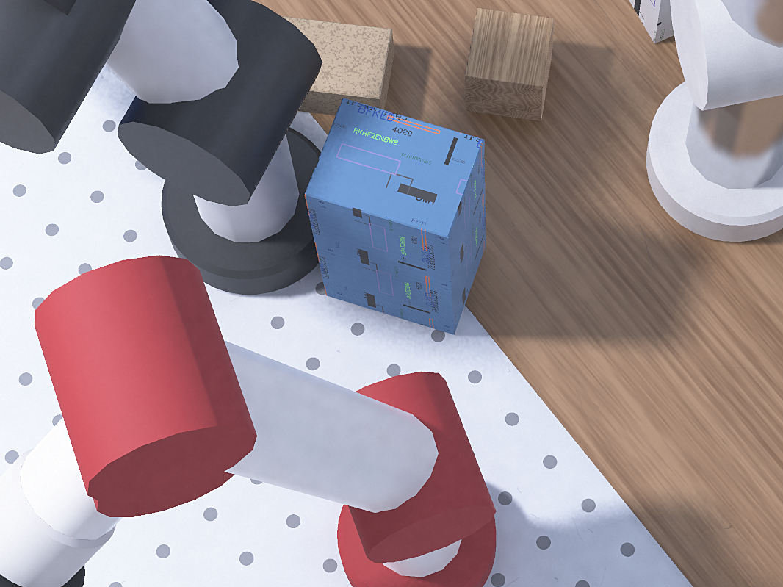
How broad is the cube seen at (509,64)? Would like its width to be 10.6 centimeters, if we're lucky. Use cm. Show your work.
Depth ≈ 134.4 cm
Edges: (468, 58), (549, 69)
Apparent size = sqrt((549 - 468)^2 + (69 - 58)^2) = 82 px
Focal length ≈ 2080 px
Physical size = depth * apparent size / focal length = 134.4 * 82 / 2080 = 5.3 cm
